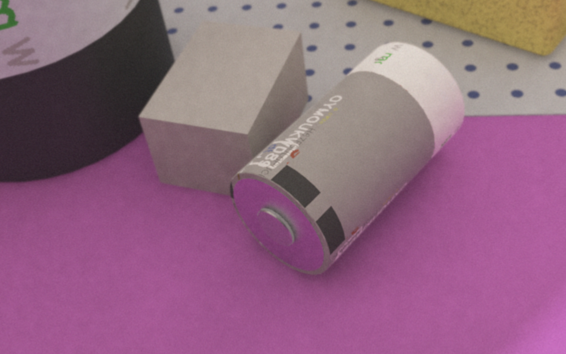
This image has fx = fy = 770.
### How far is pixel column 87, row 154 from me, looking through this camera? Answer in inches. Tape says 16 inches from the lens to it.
That's given as 16 inches.

